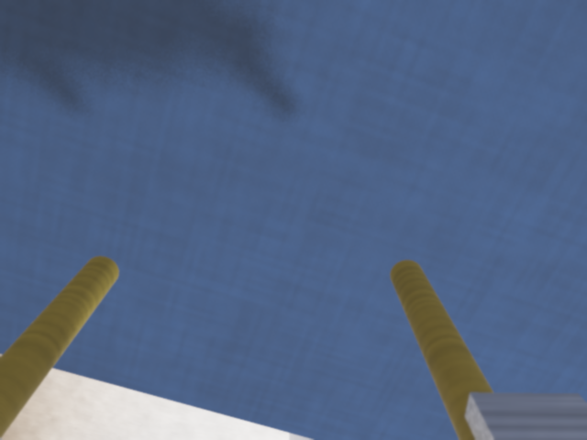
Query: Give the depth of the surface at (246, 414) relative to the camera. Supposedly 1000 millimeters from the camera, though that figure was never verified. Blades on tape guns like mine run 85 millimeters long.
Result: 298 millimeters
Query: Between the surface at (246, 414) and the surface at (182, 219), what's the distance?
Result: 145 millimeters
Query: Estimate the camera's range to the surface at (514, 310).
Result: 263 millimeters
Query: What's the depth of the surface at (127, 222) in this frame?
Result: 247 millimeters
